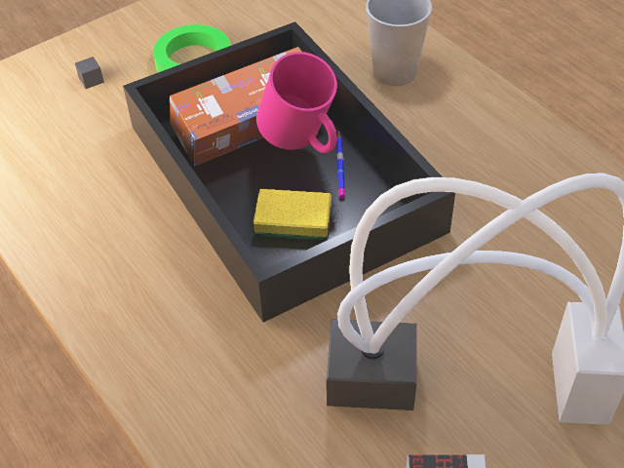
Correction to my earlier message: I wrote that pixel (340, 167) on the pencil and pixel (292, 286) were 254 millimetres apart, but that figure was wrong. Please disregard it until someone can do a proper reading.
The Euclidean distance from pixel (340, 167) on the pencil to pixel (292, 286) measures 226 millimetres.
